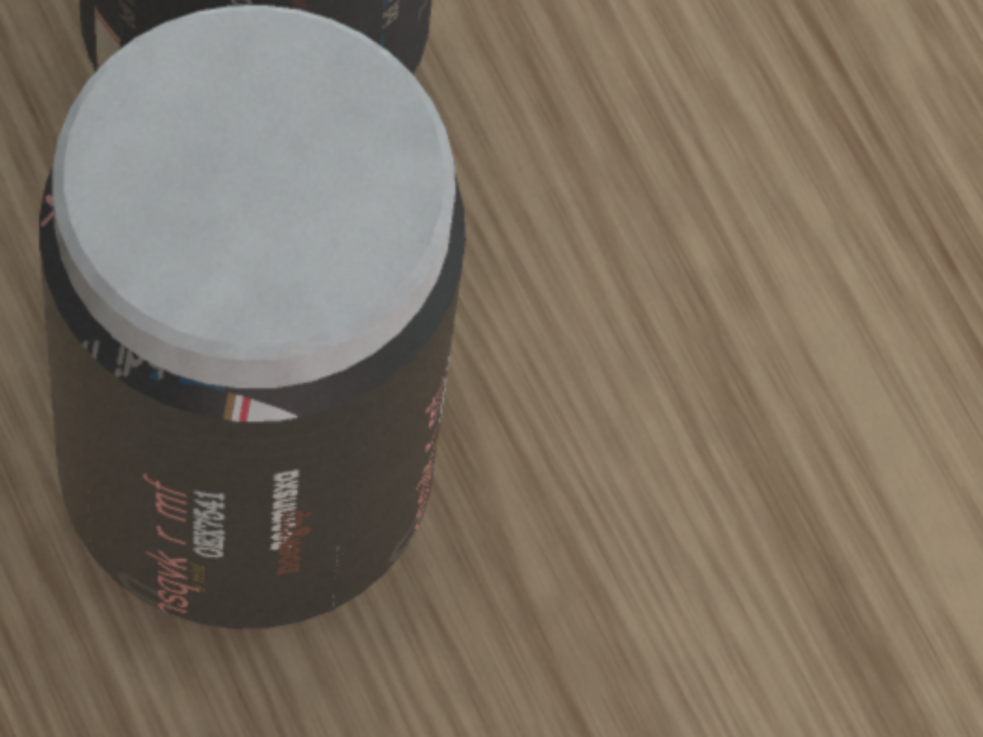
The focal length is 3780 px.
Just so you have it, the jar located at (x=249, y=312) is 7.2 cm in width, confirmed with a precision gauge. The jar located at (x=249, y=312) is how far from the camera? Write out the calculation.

Physical size ≈ 7.2 cm, as given
Edge pixels: (45, 317), (454, 317)
Size in the image = 454 - 45 = 409 px
Distance = focal length · physical size / size in the image = 3780 · 7.2 / 409 = 66.5 cm
